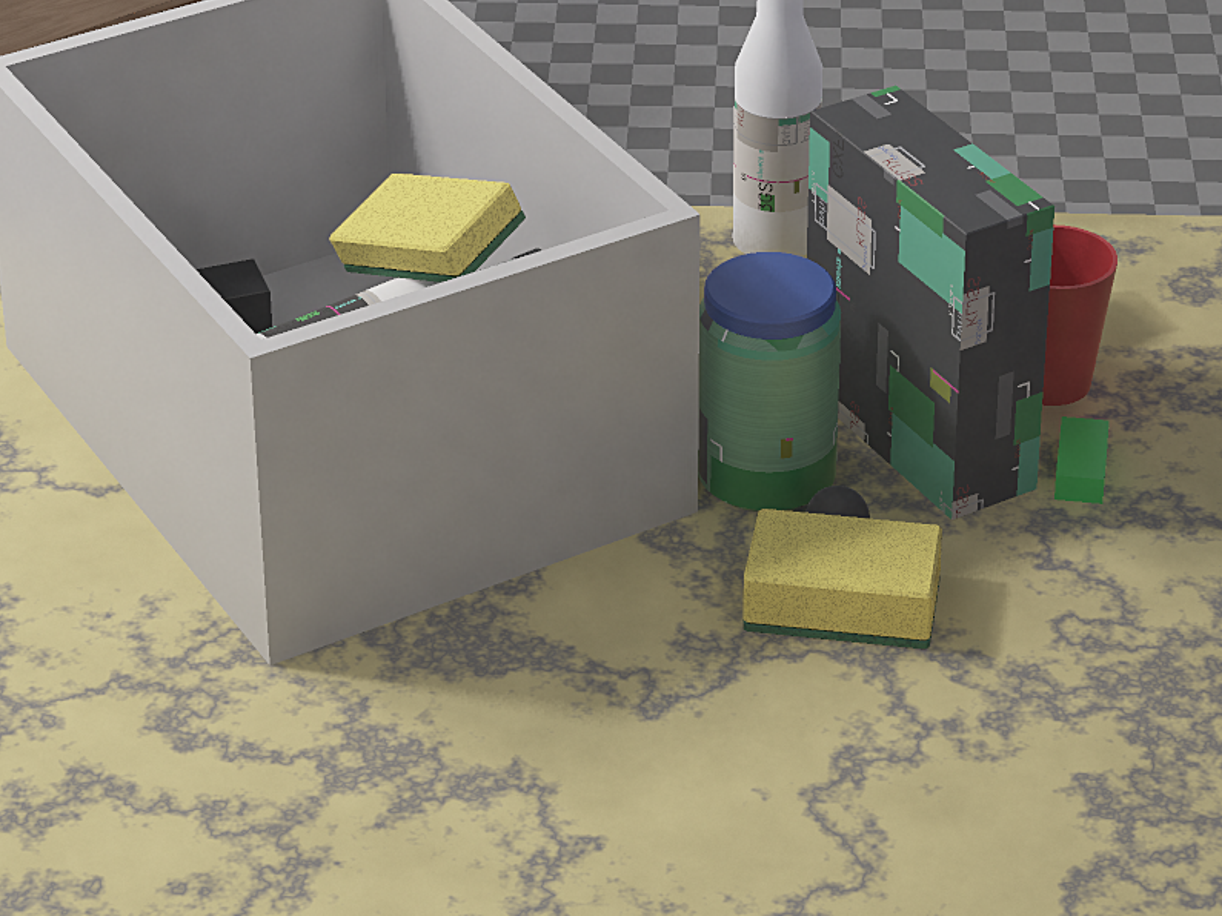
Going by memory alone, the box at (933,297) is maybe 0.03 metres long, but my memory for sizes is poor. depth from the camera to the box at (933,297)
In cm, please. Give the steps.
True span ≈ 24.0 cm
Edges: (923, 493), (933, 113)
Span in the image = √((933 − 923)² + (493 − 113)²) = 380 px
Focal length ≈ 3790 px
Distance from the camera = focal length × true span ÷ span in the image = 3790 × 24.0 ÷ 380 = 239.4 cm
